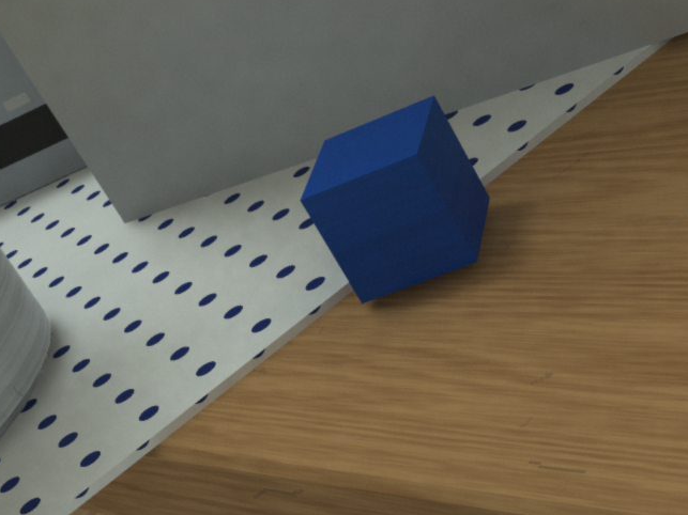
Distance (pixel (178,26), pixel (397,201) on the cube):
12.3 cm
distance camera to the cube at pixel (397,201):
34.1 cm
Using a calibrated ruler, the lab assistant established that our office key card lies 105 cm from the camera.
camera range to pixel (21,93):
54.1 cm
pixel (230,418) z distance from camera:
34.7 cm
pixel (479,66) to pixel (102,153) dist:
12.1 cm
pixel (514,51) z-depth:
41.1 cm
